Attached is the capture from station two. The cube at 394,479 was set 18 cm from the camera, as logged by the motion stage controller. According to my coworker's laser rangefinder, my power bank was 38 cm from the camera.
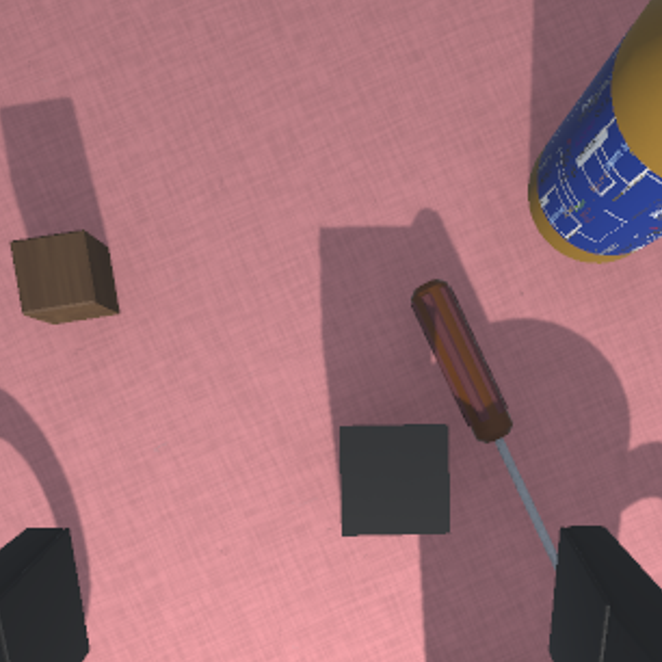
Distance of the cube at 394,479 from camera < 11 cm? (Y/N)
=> N
